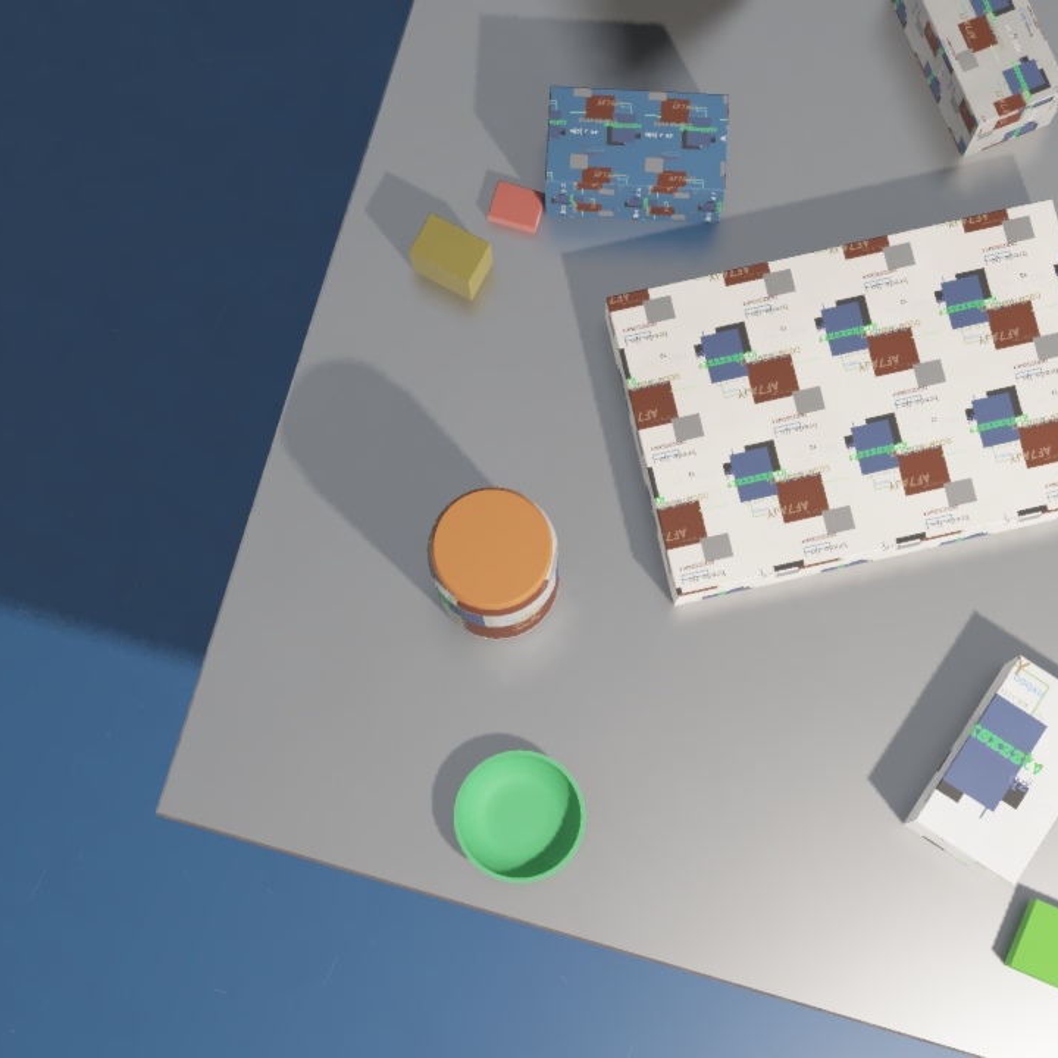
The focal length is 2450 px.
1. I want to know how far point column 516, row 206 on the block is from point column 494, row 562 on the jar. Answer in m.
Around 0.31 m
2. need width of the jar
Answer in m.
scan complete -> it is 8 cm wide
0.08 m
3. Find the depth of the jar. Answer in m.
Around 1.52 m
